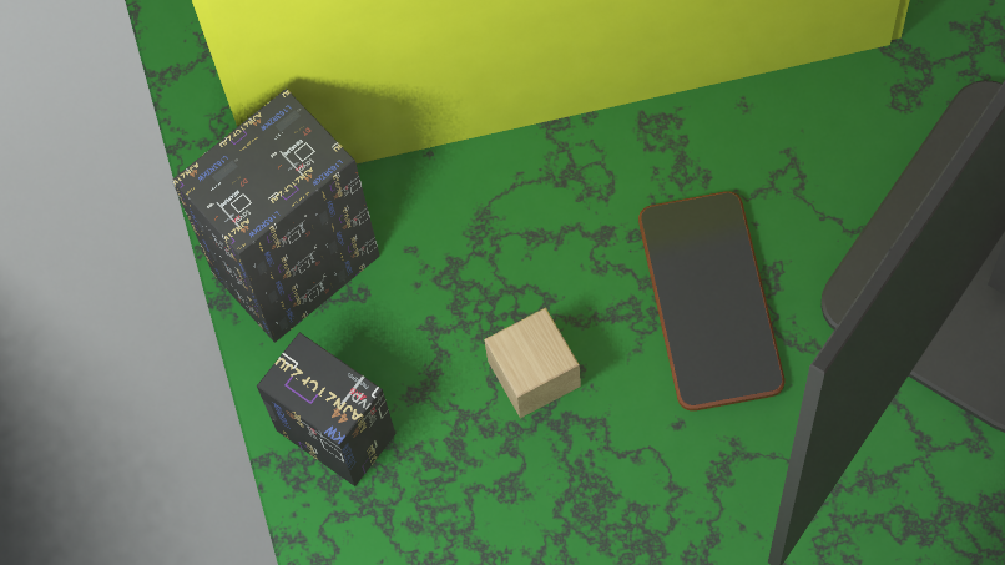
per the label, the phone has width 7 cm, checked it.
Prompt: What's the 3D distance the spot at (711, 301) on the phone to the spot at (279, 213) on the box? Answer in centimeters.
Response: 31

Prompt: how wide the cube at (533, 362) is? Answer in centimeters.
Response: 5

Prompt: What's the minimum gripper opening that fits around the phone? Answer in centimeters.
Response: 7

